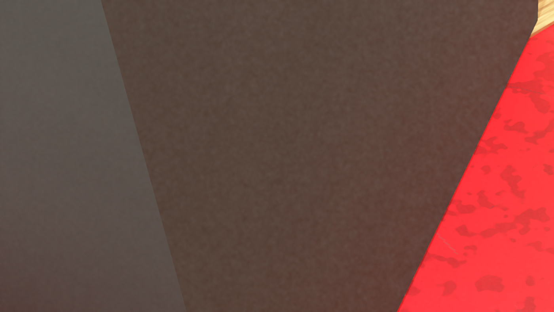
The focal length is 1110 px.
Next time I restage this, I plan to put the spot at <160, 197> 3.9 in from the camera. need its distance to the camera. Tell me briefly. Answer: 7.7 in, roughly.
